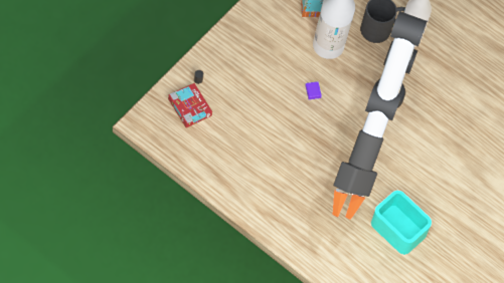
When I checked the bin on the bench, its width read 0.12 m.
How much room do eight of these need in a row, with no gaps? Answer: It works out to 0.96 m.
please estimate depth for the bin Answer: That's 4.36 m.
